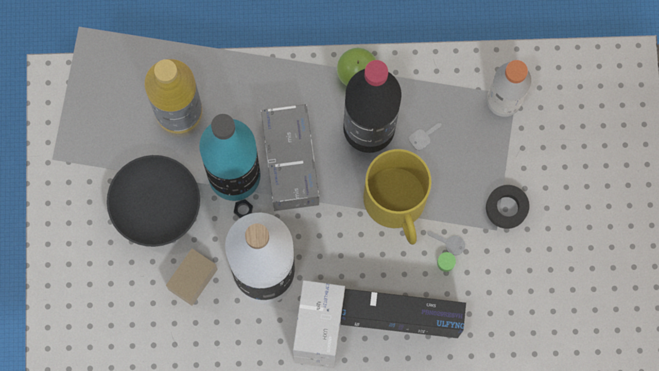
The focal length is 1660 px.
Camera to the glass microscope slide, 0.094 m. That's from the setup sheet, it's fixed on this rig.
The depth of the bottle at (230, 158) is 2.2 m.
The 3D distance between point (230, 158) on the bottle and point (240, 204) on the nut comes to 0.2 m.
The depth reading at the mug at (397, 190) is 2.4 m.
